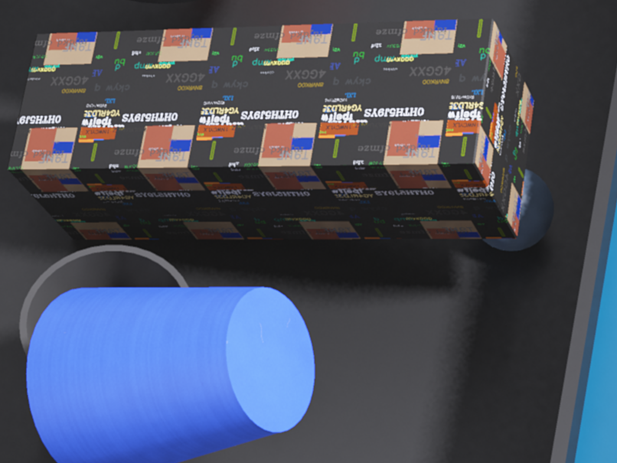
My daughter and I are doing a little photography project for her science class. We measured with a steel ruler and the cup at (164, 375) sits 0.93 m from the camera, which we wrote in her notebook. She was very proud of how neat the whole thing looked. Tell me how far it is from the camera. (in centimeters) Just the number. 93
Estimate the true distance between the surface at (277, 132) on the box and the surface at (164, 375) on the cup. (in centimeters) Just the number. 17.2
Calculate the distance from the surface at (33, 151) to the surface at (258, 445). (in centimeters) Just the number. 16.8
